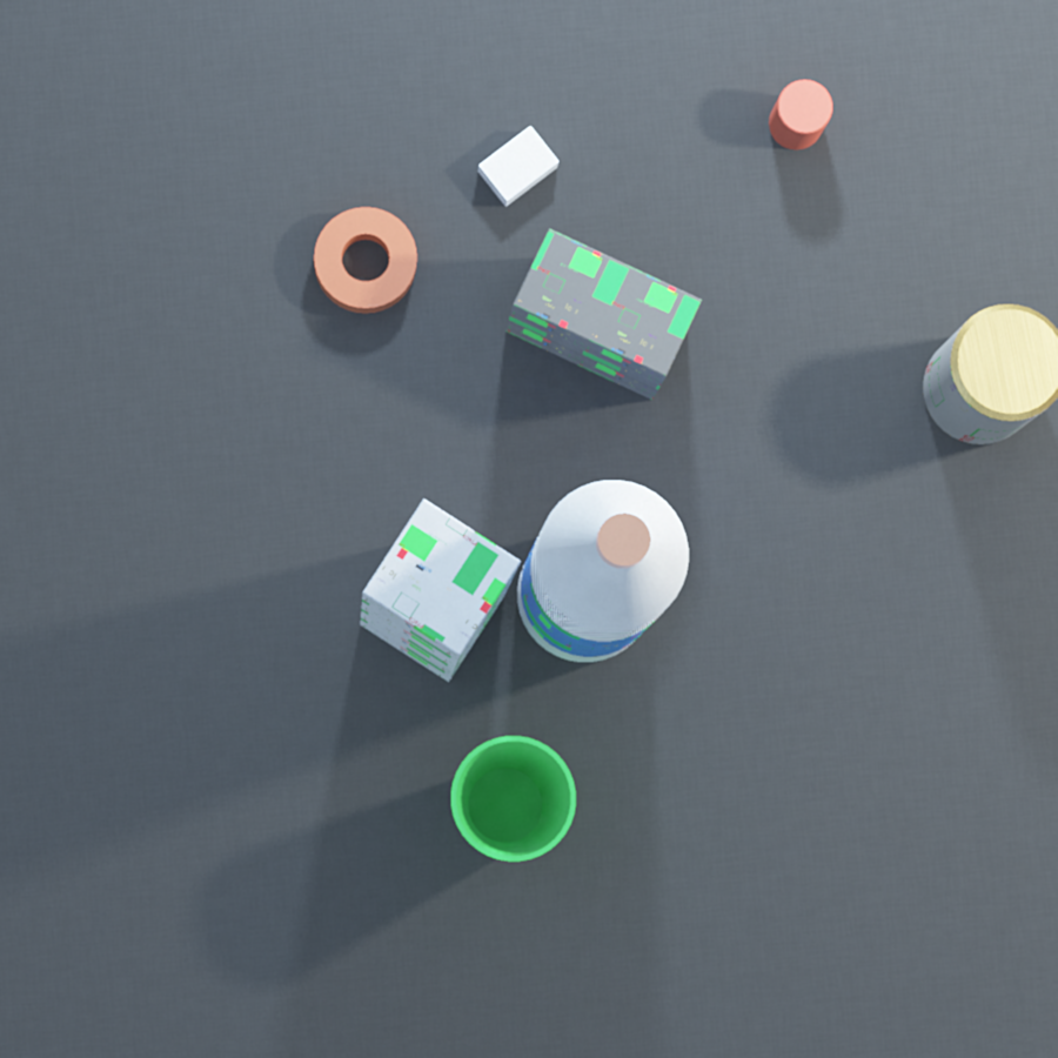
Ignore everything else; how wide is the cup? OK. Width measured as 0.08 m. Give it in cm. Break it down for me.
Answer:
Real span = 8.0 cm (from the question)
No estimate is needed, so the answer is 8.0 cm.
